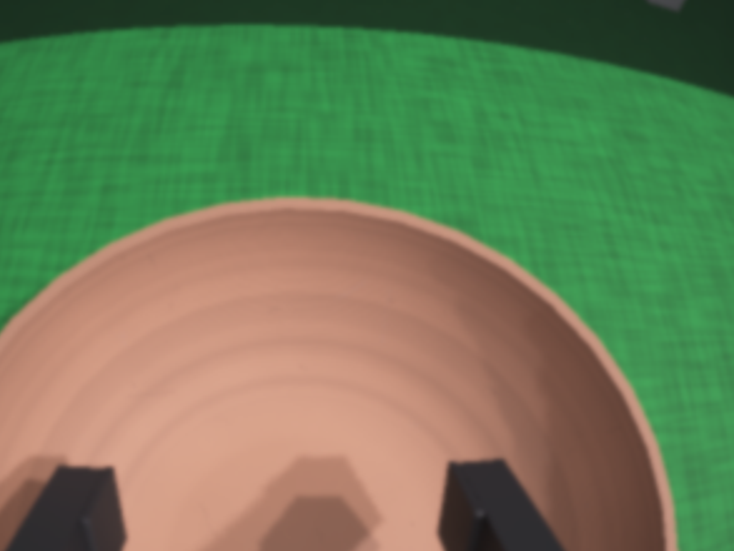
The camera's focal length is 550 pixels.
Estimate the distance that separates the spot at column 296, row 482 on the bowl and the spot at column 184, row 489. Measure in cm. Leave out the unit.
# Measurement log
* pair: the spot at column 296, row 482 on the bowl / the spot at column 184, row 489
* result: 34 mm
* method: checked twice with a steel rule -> 3.4
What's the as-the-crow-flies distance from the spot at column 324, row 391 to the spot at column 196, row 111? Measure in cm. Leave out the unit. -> 14.1
